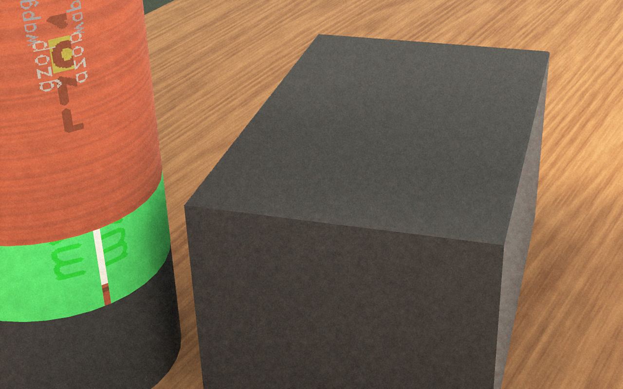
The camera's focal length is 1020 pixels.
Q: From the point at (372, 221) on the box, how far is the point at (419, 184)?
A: 1 in
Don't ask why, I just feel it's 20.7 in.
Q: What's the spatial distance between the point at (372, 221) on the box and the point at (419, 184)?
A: 1 in
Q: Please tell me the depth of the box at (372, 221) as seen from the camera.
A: 11.1 in
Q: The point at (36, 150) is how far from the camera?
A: 10.9 in
